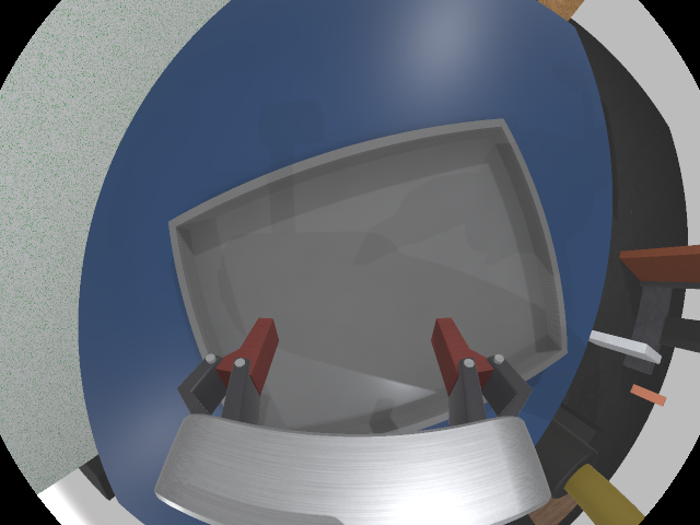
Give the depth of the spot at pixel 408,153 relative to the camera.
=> 16.1 centimeters.
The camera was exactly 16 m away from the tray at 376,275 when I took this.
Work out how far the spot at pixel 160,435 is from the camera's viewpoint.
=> 16.6 centimeters.
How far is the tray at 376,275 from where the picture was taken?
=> That 16 m doesn't fit this picture. I'd estimate 16 centimeters.
